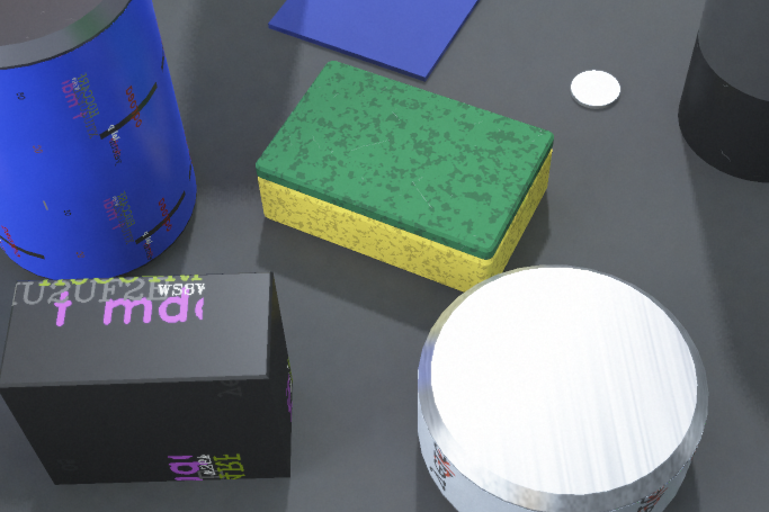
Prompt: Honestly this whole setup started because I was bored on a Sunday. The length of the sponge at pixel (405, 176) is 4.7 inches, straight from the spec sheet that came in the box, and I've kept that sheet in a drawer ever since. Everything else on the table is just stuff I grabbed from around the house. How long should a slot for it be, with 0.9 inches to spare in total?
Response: 5.6 inches

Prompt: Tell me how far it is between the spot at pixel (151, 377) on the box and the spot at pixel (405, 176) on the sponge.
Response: 6.3 inches

